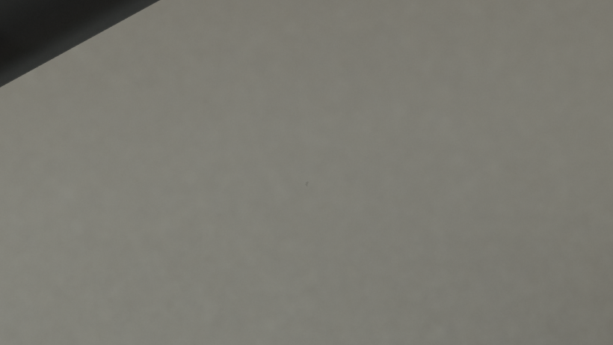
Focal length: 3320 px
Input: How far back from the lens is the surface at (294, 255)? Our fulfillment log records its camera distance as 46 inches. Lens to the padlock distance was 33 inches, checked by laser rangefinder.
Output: 46 inches.
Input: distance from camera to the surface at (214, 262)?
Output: About 46 inches.
